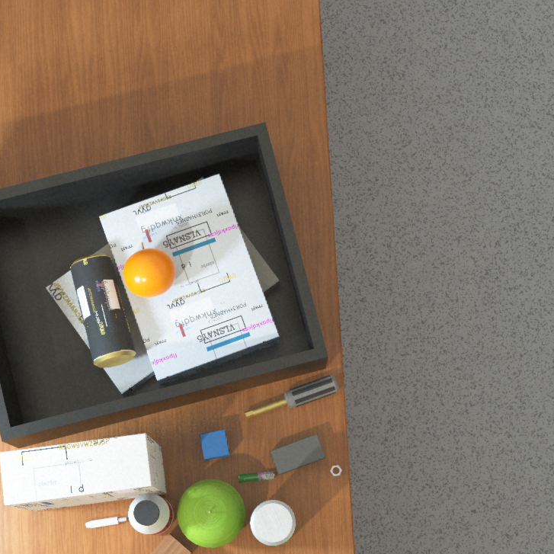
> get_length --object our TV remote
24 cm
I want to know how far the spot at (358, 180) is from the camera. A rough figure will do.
265 cm

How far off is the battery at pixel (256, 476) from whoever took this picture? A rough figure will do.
194 cm

